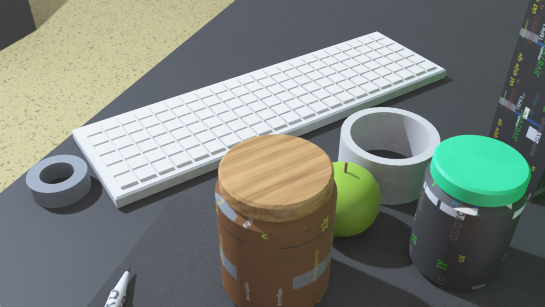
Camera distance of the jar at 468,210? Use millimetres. 389 mm
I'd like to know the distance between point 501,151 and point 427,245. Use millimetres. 91 mm
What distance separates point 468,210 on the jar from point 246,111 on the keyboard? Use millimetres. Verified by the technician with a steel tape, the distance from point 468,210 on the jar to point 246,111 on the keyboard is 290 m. That 290 m doesn't fit this picture. I'd estimate 293 mm.
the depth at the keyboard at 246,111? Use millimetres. 614 mm
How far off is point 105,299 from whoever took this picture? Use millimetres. 436 mm
